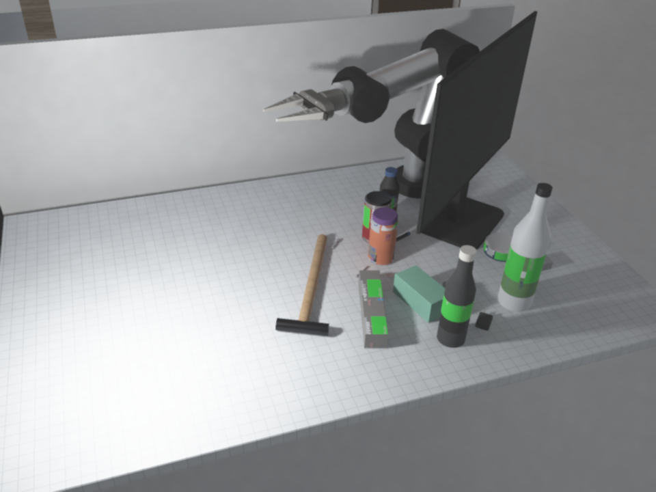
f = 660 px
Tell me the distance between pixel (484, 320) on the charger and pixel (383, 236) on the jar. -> Approximately 0.3 meters.
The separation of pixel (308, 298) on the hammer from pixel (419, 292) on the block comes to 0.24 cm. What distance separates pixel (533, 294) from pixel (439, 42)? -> Approximately 0.67 meters.
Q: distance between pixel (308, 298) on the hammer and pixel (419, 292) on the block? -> Roughly 0.24 meters. The 0.24 cm figure must have the wrong number or unit.
